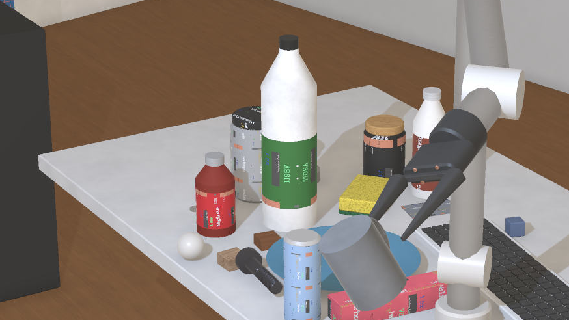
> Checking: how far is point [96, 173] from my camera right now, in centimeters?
around 314 centimeters
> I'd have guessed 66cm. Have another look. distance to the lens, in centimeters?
around 314 centimeters
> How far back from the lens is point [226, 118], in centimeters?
around 339 centimeters
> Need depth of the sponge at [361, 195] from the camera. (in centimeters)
around 298 centimeters
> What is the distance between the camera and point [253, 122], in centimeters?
around 297 centimeters
